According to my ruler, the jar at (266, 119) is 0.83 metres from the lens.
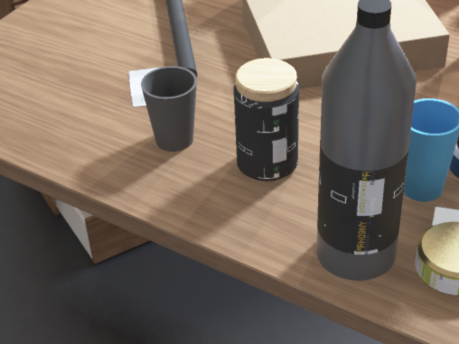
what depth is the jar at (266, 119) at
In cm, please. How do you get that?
Depth = 83.0 cm (as stated)
So the depth is 83.0 cm.
